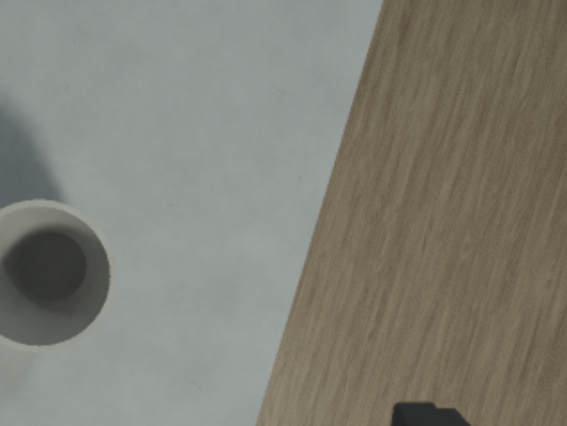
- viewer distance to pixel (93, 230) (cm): 25.3
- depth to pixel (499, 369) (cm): 126.2
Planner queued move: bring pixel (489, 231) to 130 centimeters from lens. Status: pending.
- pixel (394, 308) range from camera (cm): 119.2
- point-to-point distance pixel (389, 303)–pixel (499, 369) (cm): 27.4
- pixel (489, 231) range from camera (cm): 126.4
